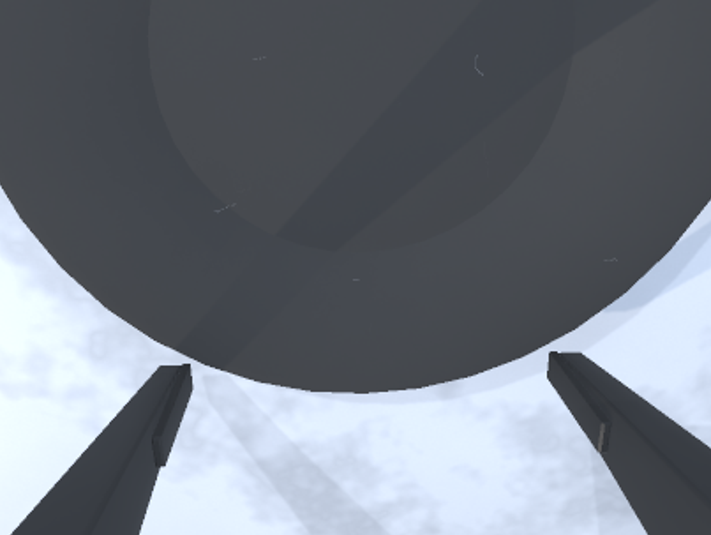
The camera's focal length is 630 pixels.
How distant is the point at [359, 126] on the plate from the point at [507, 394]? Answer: about 87 mm
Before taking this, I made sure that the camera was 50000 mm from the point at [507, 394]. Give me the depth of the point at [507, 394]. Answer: That 50000 mm doesn't fit this picture. I'd estimate 173 mm.
